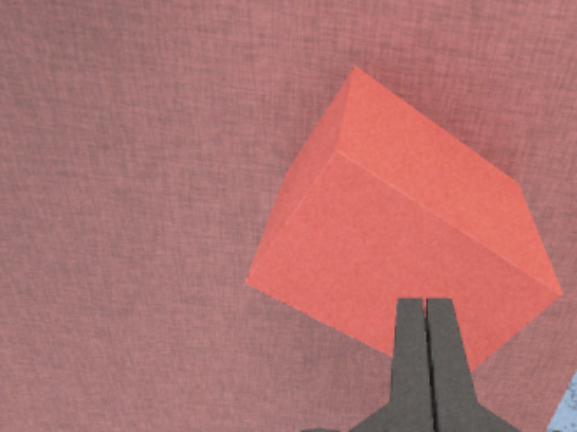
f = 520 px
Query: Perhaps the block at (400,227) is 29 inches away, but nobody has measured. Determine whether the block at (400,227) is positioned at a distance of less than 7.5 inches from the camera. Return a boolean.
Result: true
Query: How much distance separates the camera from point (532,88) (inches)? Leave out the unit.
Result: 7.4
